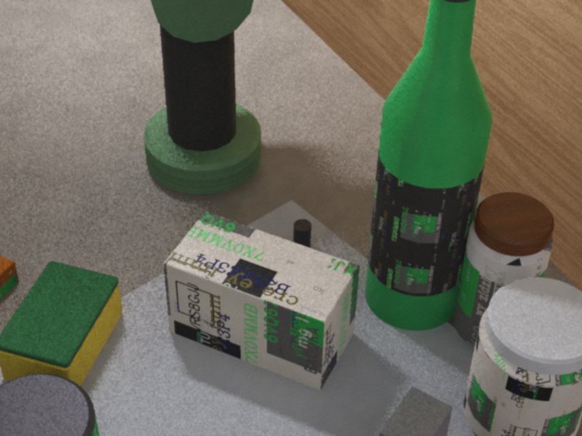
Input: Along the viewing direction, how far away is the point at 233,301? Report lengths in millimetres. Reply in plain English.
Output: Roughly 775 millimetres from the viewpoint.
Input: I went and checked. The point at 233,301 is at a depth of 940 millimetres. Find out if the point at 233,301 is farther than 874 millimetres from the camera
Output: yes
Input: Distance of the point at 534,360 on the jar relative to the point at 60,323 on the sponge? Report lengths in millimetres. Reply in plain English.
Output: 413 millimetres
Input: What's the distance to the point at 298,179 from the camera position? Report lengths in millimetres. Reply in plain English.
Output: Depth: 1178 millimetres.
